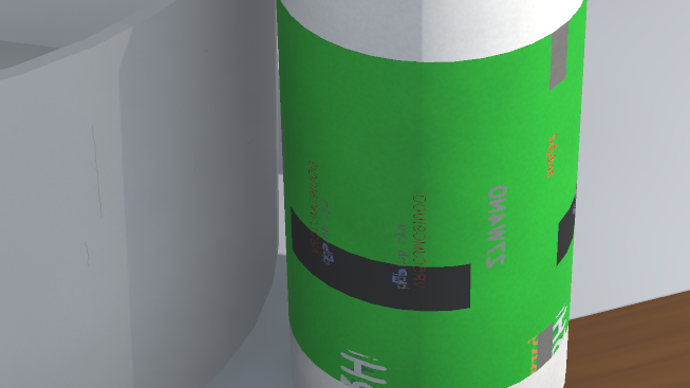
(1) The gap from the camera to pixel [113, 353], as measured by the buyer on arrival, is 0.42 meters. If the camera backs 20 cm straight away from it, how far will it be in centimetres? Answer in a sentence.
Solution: That comes to 62 cm.
